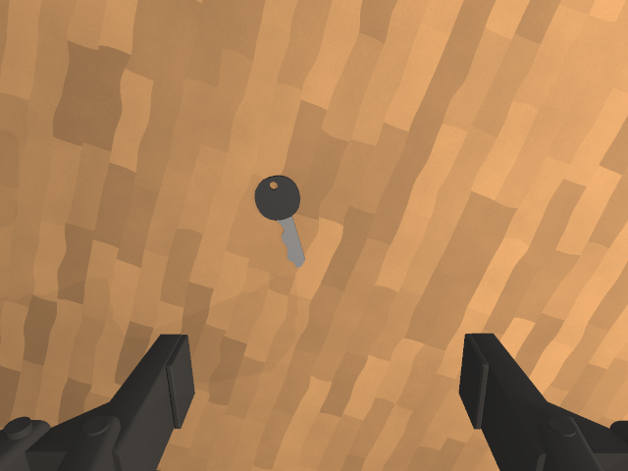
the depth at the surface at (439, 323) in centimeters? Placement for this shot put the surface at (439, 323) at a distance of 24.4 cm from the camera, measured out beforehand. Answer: 24.4 cm
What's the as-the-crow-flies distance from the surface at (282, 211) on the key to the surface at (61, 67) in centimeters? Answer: 11.6 cm
